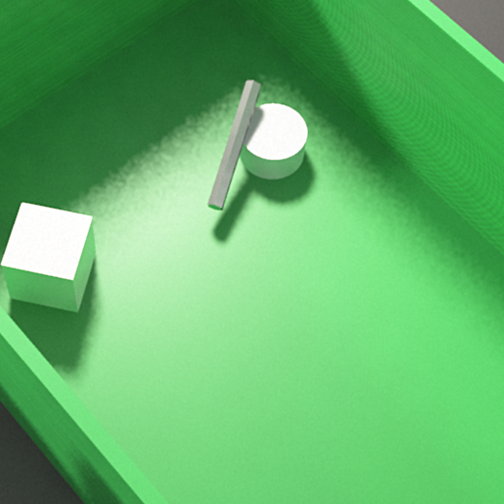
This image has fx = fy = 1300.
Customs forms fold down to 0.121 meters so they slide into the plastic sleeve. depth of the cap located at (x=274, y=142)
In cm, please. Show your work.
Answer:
Actual size ≈ 3.2 cm
Edges: (247, 133), (303, 151)
Apparent size = √((303 − 247)² + (151 − 133)²) = 59 px
Distance = focal length × actual size ÷ apparent size = 1300 × 3.2 ÷ 59 = 70.5 cm
